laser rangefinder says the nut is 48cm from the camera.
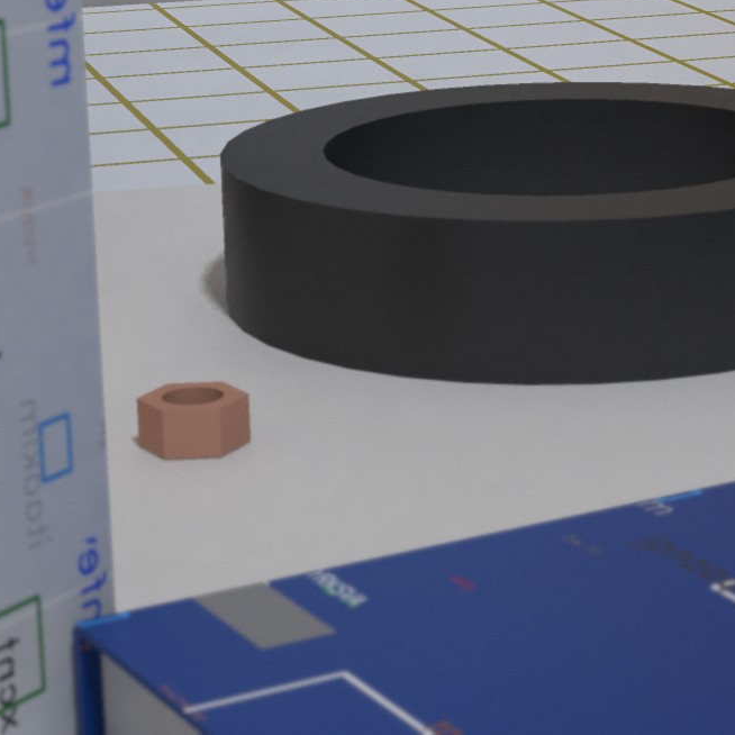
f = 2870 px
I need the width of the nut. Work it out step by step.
Distance ≈ 48.0 cm (given)
Edge pixels: (138, 423), (249, 418)
Size in the image = √((249 - 138)² + (423 - 418)²) = 111 px
Real size = distance · size in the image / focal length = 48.0 · 111 / 2870 = 1.9 cm
